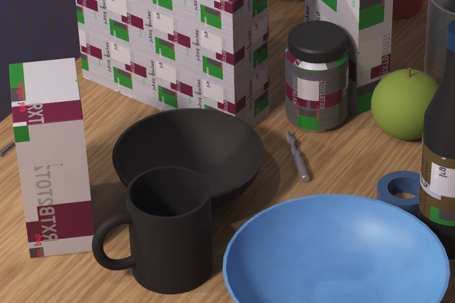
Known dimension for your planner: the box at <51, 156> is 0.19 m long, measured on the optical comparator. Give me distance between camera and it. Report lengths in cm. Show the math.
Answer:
Real size = 19.0 cm (your figure)
Opposite edges: (41, 61), (61, 254)
Size in the image = sqrt((61 - 41)**2 + (254 - 61)**2) = 194 px
Focal length ~ 1620 px
Depth = focal length * real size / size in the image = 1620 * 19.0 / 194 = 158.7 cm
